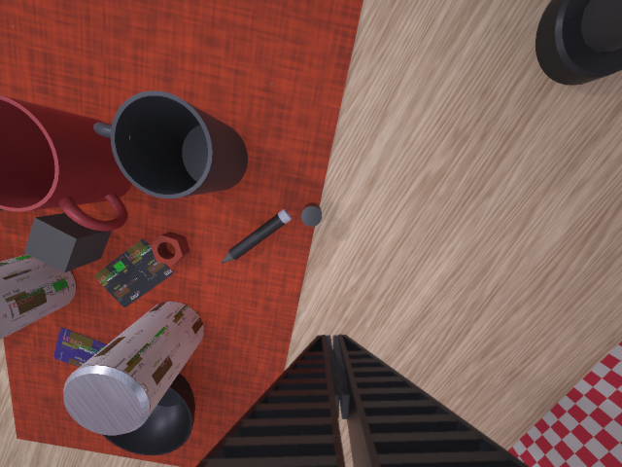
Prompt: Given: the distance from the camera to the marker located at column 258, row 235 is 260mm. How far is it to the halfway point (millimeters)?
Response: That comes to 130mm.

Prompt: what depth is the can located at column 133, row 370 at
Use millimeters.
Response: That's 201mm.

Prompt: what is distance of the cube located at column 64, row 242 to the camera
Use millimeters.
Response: 236mm.

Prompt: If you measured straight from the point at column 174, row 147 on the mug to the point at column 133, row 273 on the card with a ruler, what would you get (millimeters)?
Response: It comes to 168mm.

